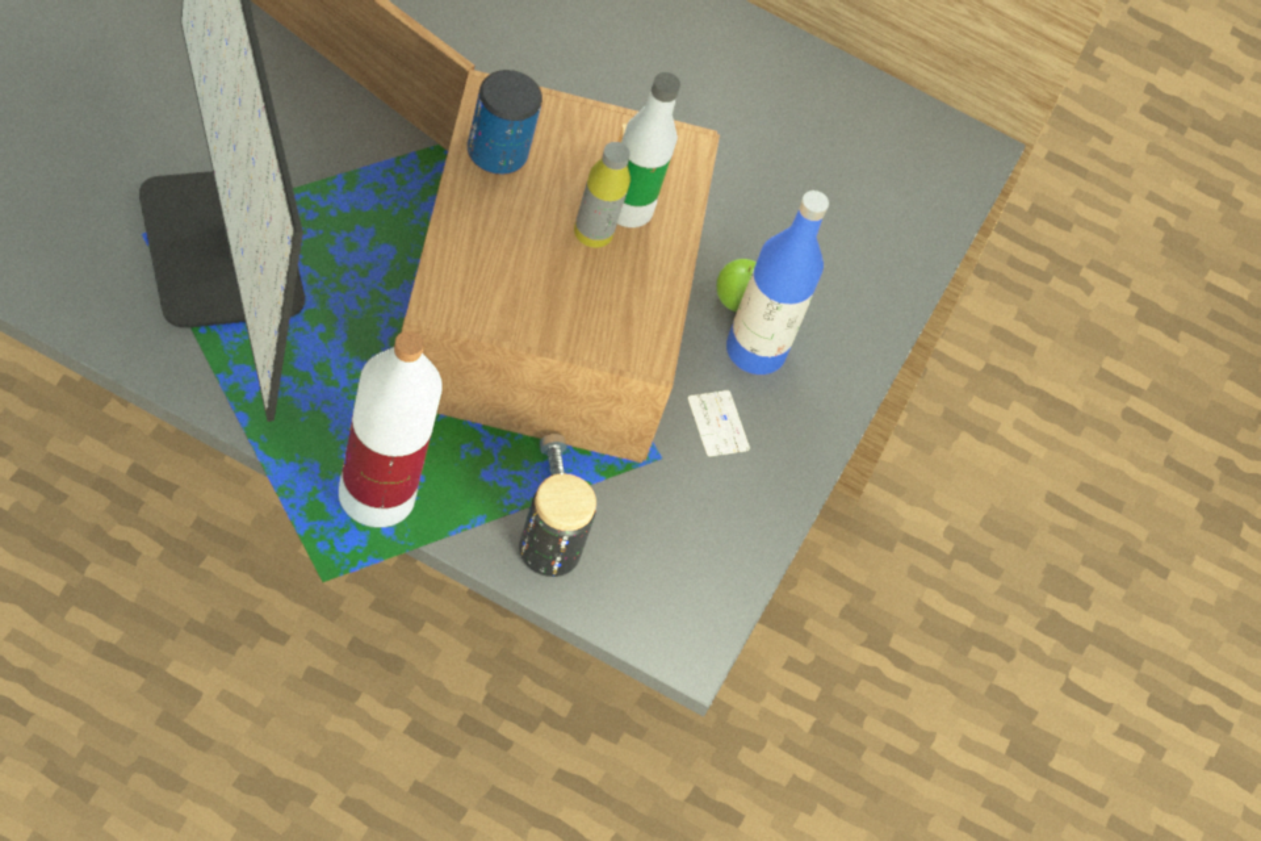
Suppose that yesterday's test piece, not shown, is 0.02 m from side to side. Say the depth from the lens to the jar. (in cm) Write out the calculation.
Physical size ~ 7.0 cm
Edge pixels: (528, 515), (588, 535)
Apparent size = sqrt((588 - 528)**2 + (535 - 515)**2) = 63 px
Focal length ~ 2810 px
Distance = focal length * physical size / apparent size = 2810 * 7.0 / 63 = 312.2 cm
